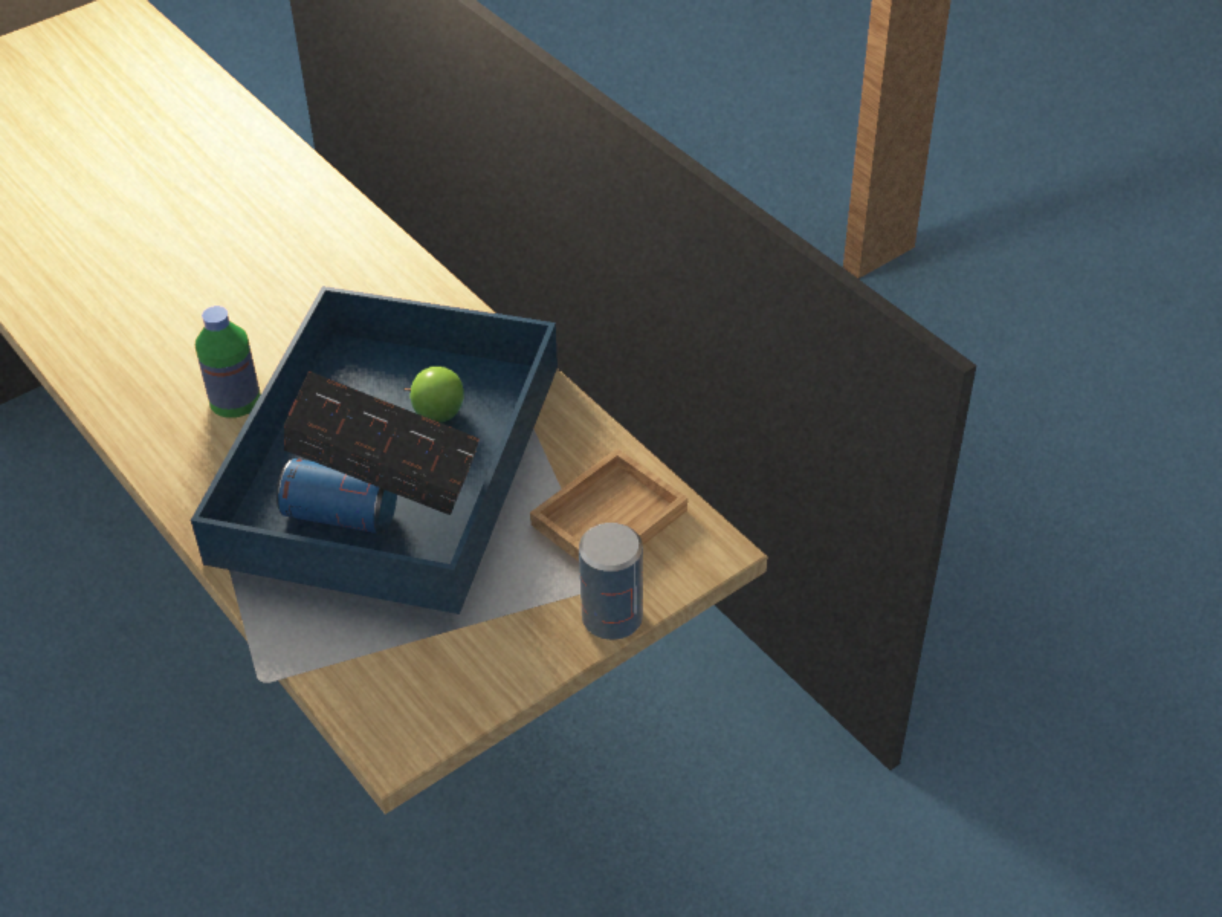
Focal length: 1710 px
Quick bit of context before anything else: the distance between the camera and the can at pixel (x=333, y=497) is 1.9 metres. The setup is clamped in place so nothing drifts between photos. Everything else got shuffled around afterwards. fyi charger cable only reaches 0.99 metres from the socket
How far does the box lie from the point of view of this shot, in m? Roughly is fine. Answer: Around 1.8 metres
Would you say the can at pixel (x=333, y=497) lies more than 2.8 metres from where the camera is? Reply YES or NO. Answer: NO
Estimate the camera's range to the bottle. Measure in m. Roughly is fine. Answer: Around 2 metres
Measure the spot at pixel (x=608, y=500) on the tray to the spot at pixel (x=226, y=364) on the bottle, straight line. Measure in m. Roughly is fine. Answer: Around 0.5 metres
